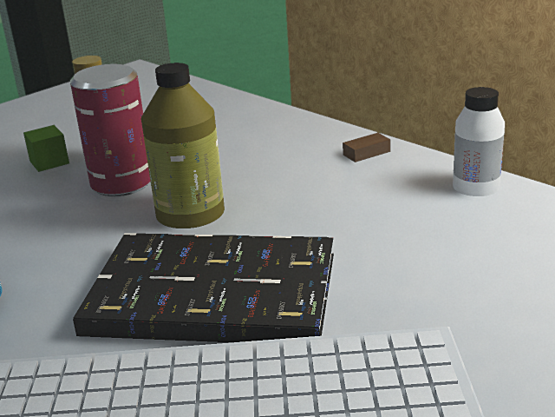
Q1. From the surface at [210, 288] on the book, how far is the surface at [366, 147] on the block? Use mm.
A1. 299 mm

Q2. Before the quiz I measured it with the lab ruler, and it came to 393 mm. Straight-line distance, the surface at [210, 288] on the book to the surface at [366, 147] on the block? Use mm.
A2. 393 mm

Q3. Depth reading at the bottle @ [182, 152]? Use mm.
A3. 938 mm

